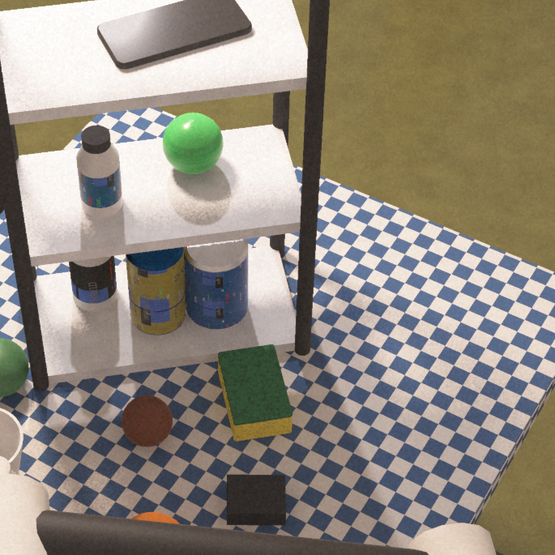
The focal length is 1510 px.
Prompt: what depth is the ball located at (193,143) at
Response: Approximately 1.61 m

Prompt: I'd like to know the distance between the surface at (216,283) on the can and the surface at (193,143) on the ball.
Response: Approximately 0.18 m

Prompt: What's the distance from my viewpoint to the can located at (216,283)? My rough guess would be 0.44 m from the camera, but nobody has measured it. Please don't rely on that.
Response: Approximately 1.7 m

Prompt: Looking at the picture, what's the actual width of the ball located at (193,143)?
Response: Approximately 0.07 m

